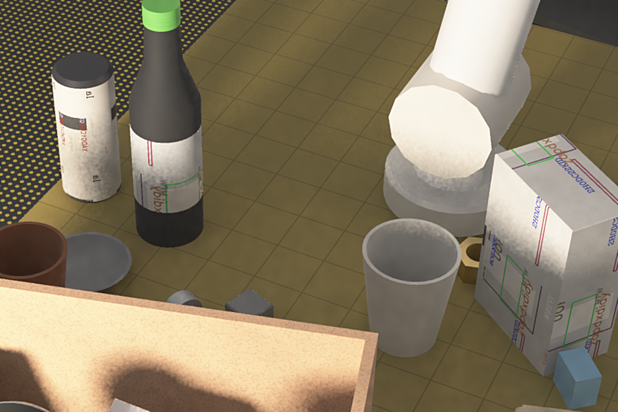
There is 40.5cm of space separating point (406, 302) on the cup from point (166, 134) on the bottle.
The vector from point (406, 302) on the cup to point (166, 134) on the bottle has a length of 40.5cm.
